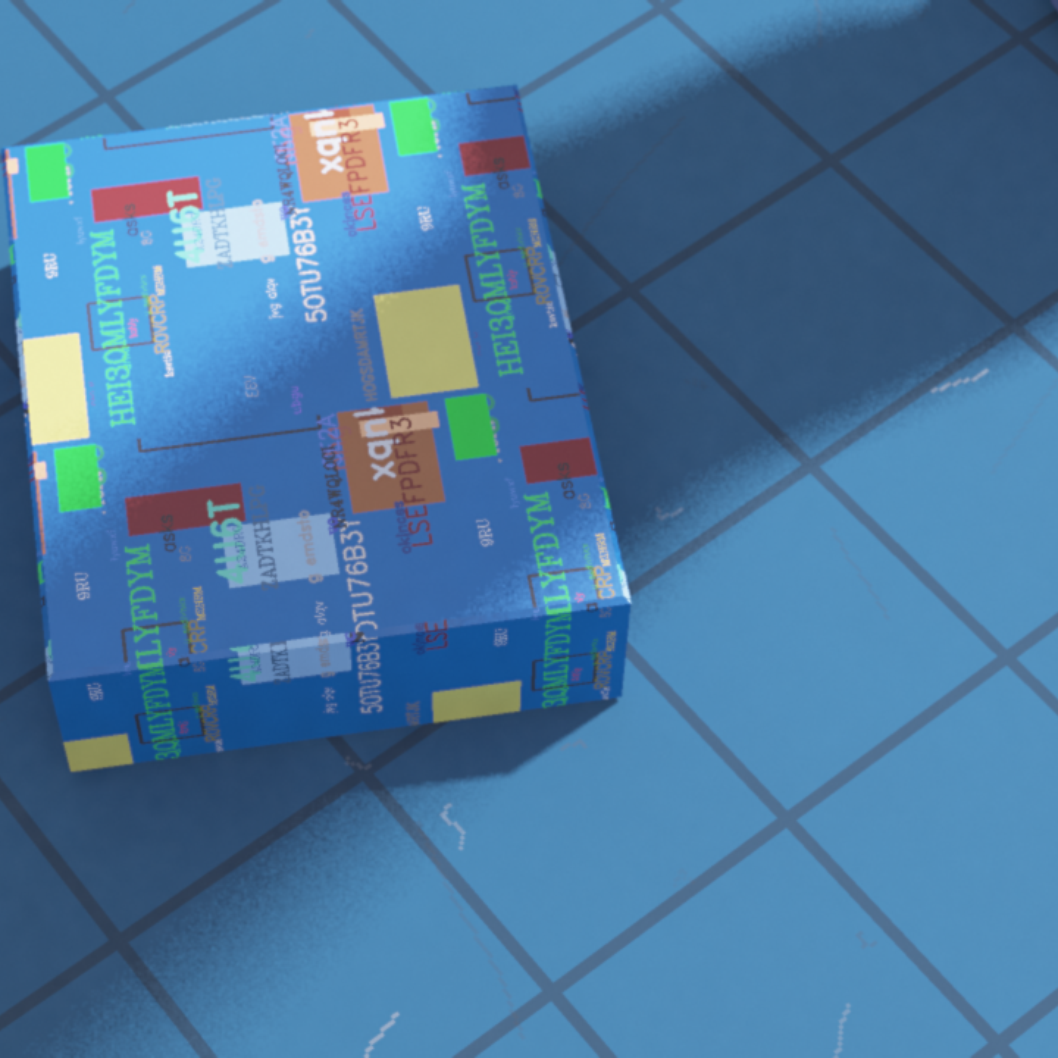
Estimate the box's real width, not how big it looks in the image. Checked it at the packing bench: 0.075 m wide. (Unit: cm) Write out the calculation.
Real size = 7.5 cm (from the question)
There's nothing to calculate: the width is 7.5 cm.
